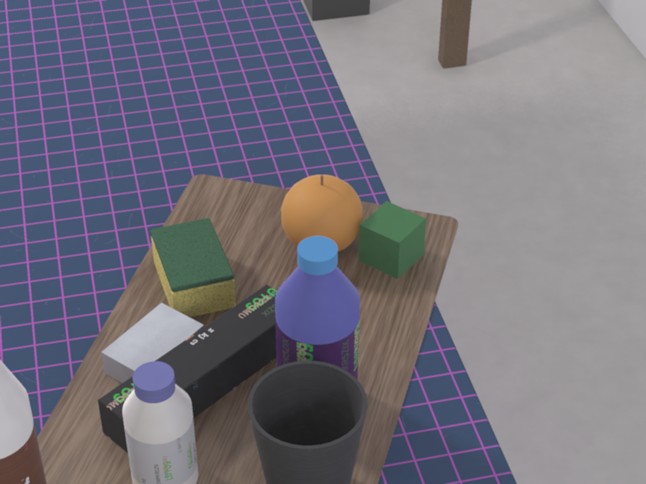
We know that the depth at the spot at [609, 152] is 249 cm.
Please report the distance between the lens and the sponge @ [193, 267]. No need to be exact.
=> ~95 cm
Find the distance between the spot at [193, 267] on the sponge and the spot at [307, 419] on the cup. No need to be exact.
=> ~18 cm
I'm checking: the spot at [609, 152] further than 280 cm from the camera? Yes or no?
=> No
